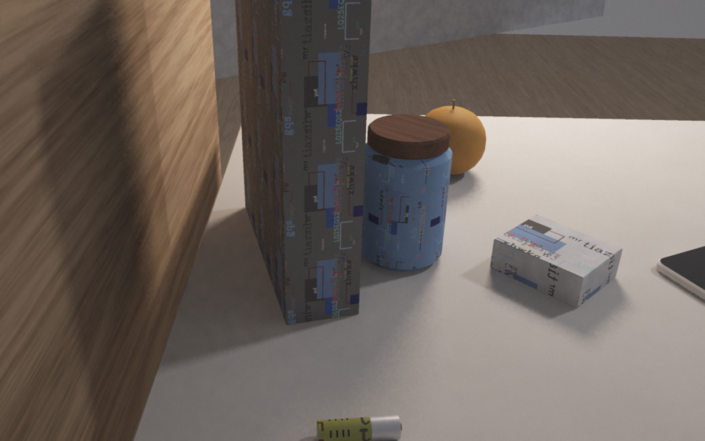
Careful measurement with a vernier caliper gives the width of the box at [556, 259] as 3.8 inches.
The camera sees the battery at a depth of 16.1 inches.
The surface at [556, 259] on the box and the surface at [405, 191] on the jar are 5.2 inches apart.
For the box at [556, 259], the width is 3.8 inches.
